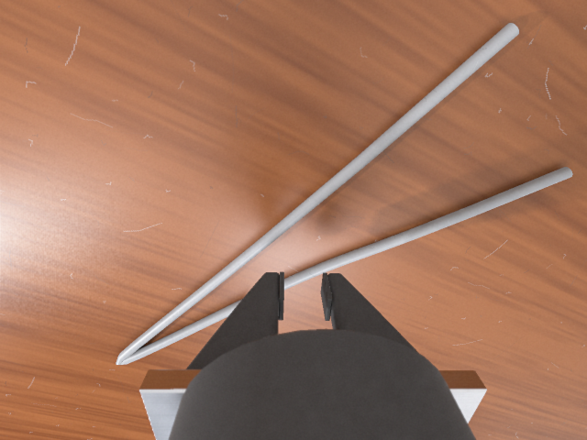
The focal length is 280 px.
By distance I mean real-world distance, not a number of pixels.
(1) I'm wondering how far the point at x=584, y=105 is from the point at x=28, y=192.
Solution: About 236 mm.
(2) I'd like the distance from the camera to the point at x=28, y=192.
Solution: About 122 mm.
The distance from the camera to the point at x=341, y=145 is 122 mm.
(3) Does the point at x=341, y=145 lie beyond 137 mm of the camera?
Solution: No.
